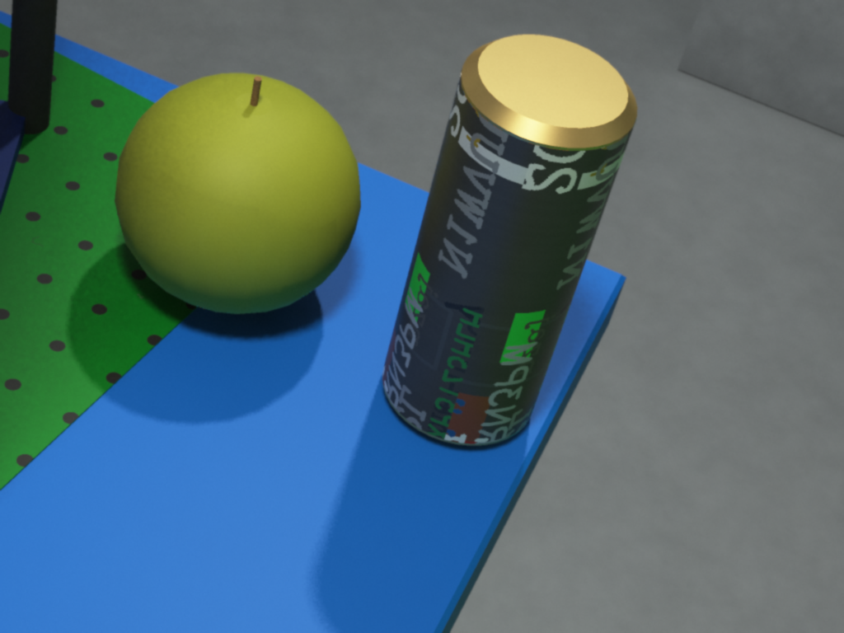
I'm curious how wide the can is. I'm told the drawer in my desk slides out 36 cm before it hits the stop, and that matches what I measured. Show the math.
Depth ≈ 52.9 cm
Edges: (424, 213), (582, 266)
Apparent span = √((582 - 424)² + (266 - 213)²) = 167 px
Focal length ≈ 1720 px
Physical span = depth · apparent span / focal length = 52.9 · 167 / 1720 = 5.1 cm
